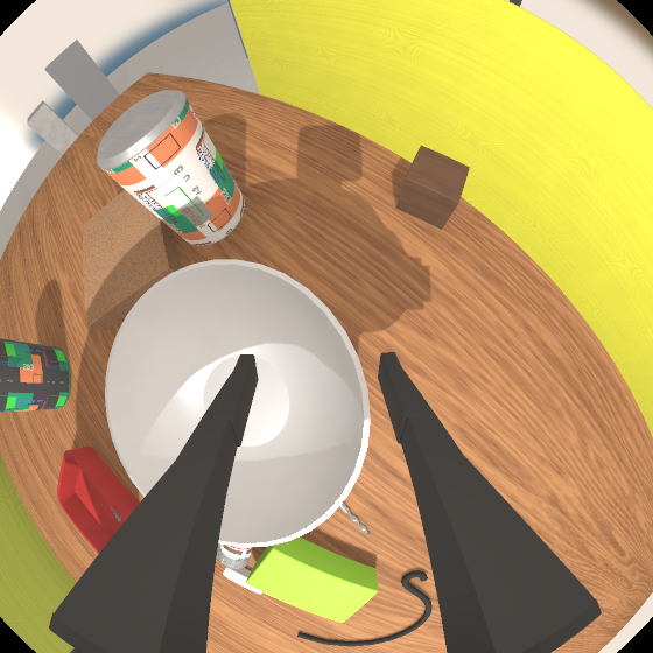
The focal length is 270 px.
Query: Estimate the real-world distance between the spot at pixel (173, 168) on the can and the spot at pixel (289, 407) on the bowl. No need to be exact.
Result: 17 cm
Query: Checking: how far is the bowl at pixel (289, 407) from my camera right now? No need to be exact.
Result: 18 cm
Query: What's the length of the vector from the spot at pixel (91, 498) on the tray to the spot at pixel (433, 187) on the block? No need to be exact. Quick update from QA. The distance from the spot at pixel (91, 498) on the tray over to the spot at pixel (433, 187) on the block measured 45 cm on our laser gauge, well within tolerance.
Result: 45 cm
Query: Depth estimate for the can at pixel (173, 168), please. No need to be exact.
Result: 12 cm
